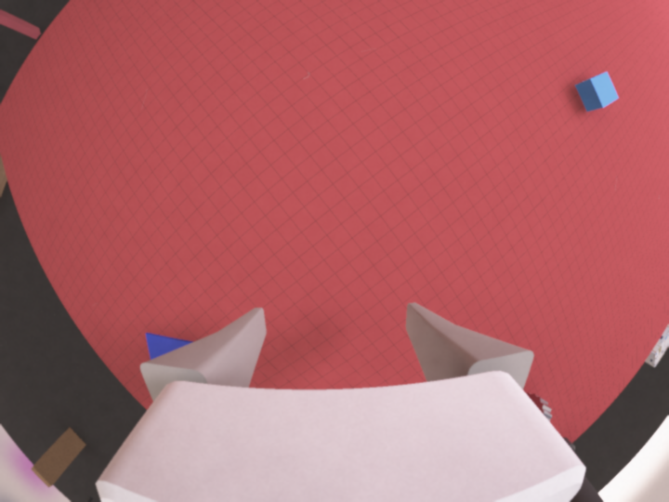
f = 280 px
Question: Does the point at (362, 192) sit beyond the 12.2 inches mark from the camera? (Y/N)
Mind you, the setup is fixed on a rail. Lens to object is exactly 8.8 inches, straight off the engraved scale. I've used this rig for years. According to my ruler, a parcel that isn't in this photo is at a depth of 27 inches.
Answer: N

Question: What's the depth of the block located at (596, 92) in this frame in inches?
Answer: 7.1 inches

